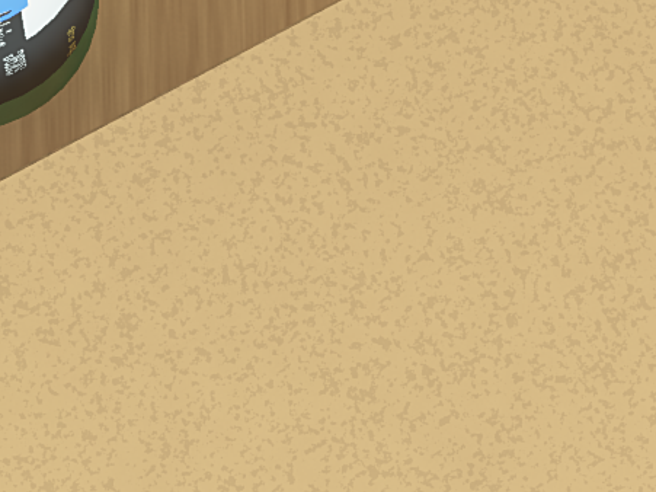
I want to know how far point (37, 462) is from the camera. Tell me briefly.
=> 91.5 centimeters, roughly.
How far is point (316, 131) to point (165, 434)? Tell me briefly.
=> Around 7 centimeters.
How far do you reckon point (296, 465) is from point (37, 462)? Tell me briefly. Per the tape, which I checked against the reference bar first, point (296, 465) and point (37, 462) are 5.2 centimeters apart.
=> 5.2 centimeters
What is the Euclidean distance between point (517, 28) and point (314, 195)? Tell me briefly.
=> Straight line: 5.5 centimeters.
